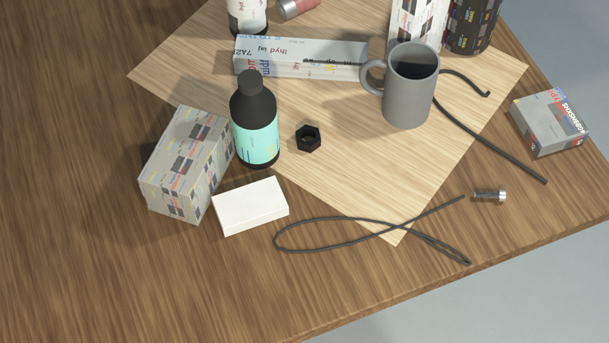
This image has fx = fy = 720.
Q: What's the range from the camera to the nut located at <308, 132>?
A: 985 mm
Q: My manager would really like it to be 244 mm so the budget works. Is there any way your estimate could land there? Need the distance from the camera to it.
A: 985 mm
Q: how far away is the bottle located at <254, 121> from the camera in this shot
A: 871 mm
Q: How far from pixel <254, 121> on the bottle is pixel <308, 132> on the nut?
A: 131 mm
